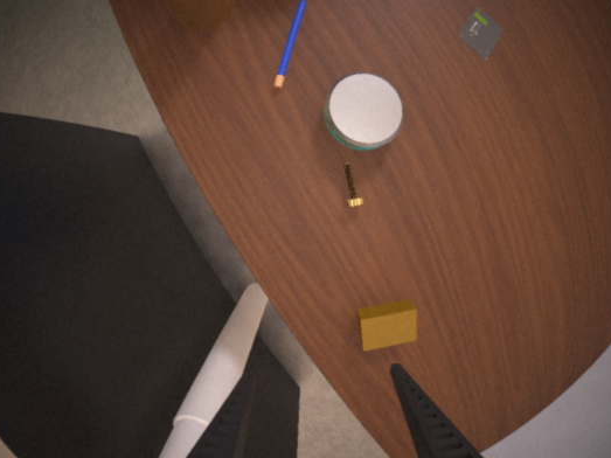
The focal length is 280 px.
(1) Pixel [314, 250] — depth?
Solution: about 12.7 in
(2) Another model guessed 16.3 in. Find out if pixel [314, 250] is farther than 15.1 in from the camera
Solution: nope
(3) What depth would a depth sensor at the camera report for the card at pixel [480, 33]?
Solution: about 10.5 in
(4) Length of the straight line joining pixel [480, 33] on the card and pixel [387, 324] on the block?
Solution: about 16.7 in
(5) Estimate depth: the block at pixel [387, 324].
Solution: about 12 in
